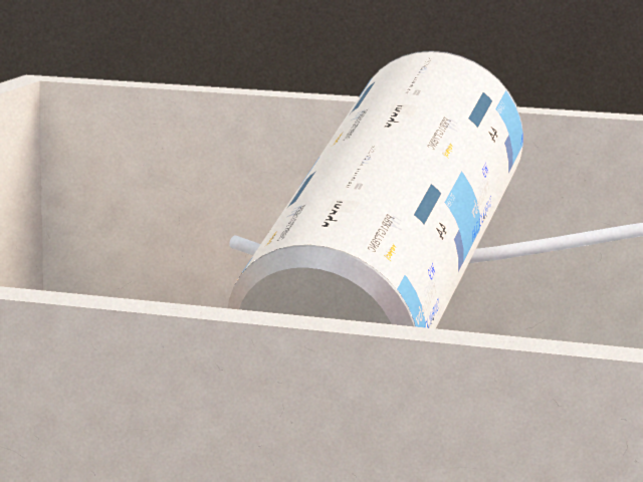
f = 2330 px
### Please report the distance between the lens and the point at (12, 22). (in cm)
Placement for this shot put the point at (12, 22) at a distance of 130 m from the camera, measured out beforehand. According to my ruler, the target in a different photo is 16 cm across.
Roughly 128 cm. The 130 m figure must have the wrong number or unit.

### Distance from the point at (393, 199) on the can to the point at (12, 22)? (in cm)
Approx. 68 cm.

